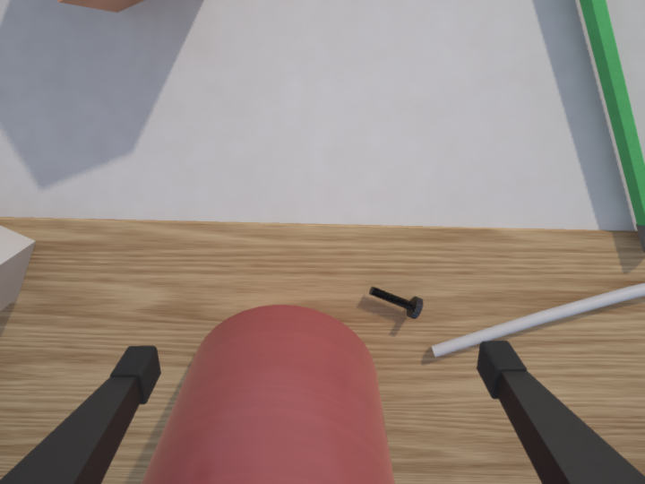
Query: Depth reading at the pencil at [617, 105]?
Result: 16.9 centimeters
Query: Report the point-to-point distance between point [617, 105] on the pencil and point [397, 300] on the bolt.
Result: 11 centimeters
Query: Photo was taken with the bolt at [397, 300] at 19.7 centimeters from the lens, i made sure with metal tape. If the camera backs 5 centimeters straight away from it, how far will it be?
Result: 24.7 centimeters
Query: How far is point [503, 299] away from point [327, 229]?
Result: 8.4 centimeters
